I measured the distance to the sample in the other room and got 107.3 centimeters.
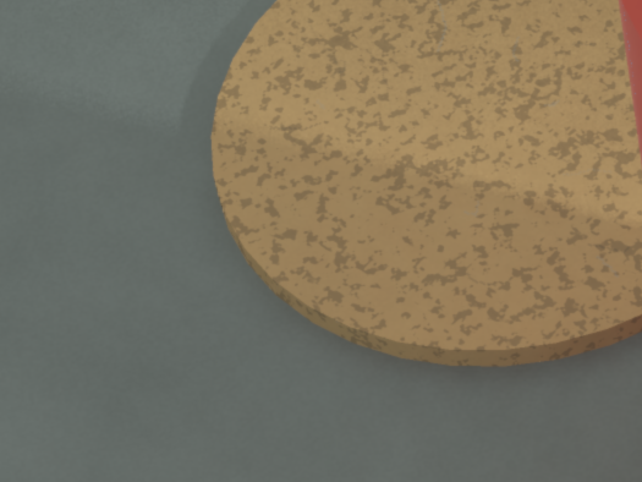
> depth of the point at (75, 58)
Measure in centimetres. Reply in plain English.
88.4 centimeters from the camera.
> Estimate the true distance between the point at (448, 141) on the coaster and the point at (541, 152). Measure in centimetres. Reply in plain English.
Roughly 1.5 centimeters.
